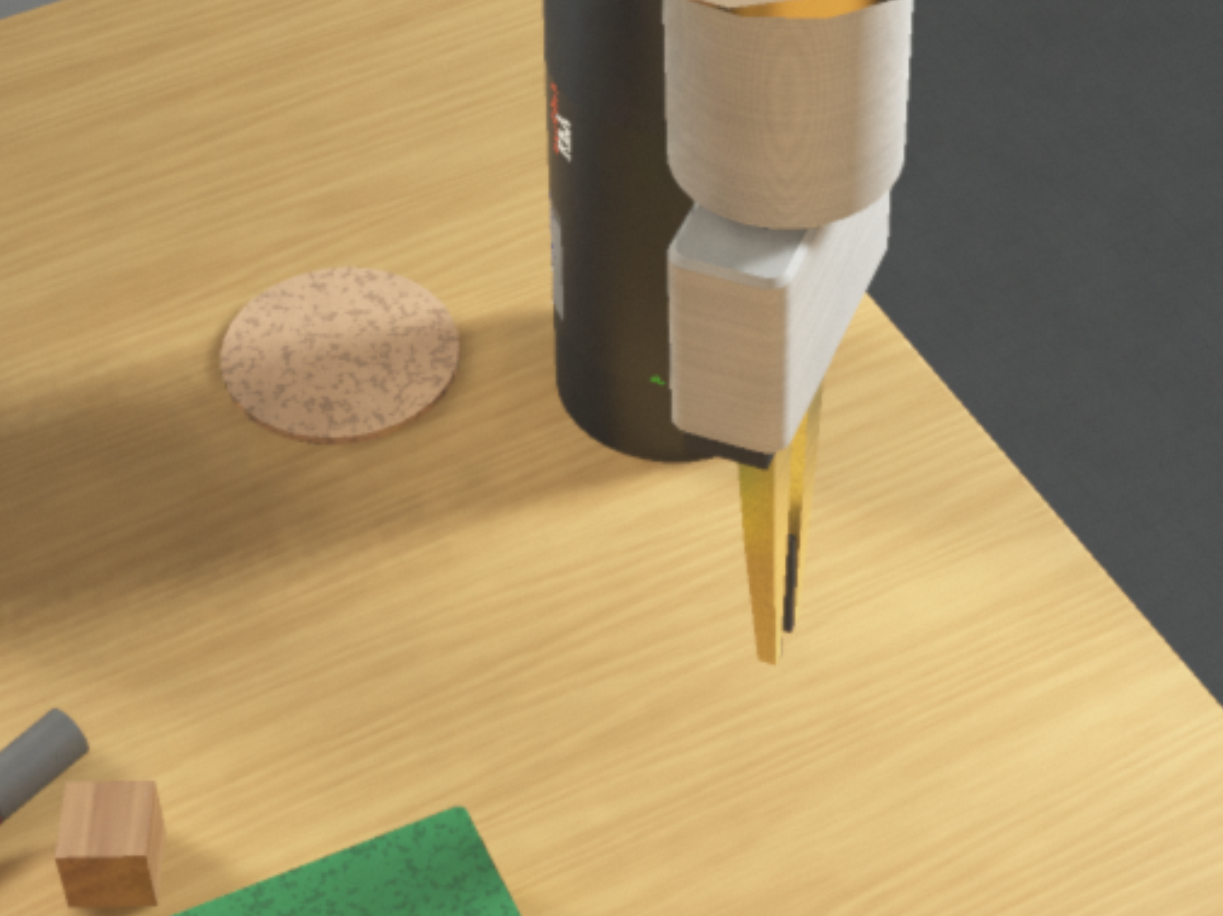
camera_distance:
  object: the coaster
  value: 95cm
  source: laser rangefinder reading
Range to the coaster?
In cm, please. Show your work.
Depth = 95.0 cm (your figure)
Answer: 95.0 cm
